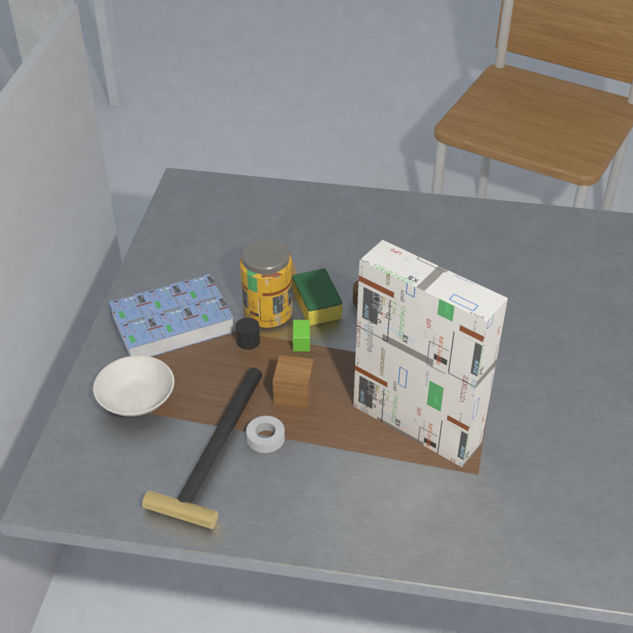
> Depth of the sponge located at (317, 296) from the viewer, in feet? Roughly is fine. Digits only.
6
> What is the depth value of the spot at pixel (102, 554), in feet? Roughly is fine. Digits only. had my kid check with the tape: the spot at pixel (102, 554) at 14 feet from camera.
14
